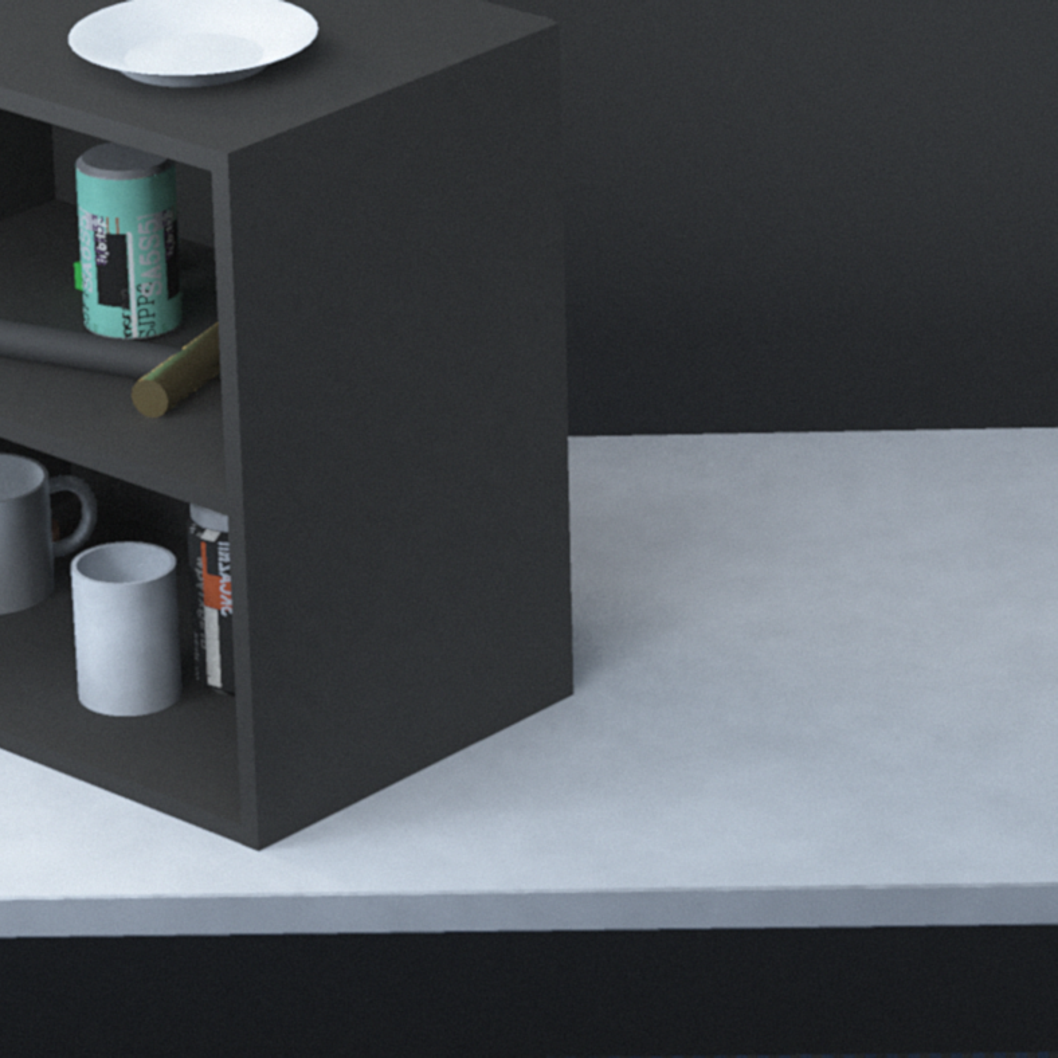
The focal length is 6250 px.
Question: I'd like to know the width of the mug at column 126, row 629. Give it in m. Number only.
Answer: 0.07

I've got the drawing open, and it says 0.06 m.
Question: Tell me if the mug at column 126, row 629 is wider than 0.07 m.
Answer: no

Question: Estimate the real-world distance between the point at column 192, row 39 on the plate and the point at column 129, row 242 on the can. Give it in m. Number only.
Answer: 0.16

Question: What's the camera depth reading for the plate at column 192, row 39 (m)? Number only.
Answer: 3.54

